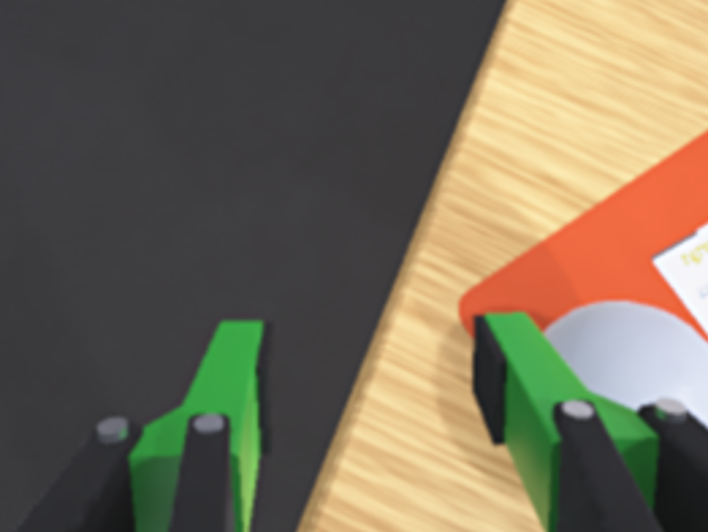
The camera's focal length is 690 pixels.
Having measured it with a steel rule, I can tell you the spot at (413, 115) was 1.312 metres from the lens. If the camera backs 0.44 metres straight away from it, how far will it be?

Going by the figure you gave, it's 1.752 metres.

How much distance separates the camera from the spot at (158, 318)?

1.06 metres from the camera.

